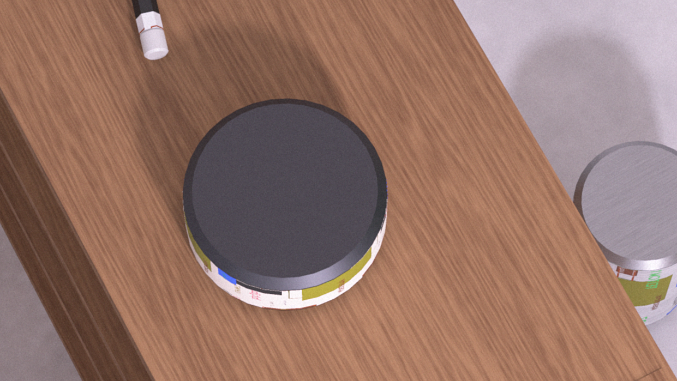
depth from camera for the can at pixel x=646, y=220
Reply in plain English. Maybe 5.3ft.
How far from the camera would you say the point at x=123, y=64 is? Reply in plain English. Somewhere near 4.3ft.
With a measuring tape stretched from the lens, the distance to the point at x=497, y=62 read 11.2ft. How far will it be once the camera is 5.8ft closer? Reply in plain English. Going by the figure you gave, it's 5.4ft.
